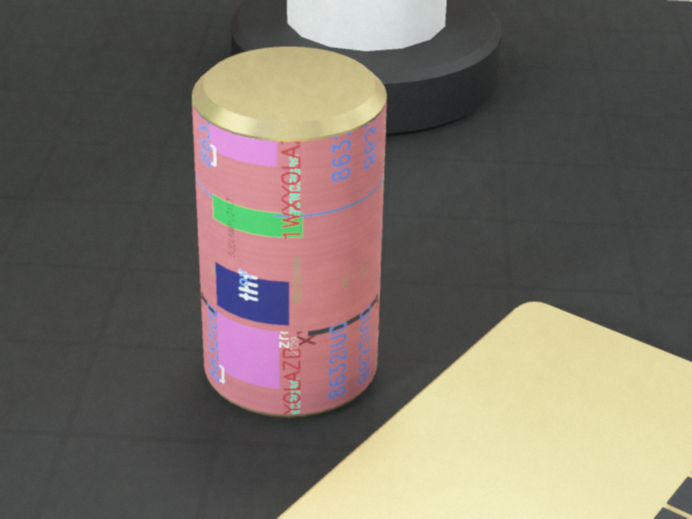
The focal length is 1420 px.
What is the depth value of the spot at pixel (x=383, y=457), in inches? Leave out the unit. 19.2
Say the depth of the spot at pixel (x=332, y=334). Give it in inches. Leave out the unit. 19.8
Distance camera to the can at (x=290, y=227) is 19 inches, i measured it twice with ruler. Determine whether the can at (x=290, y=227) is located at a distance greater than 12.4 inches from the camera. yes
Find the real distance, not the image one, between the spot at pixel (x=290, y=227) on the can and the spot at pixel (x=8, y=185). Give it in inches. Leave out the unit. 9.4
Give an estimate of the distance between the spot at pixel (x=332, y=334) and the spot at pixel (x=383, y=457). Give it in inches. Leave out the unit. 1.9
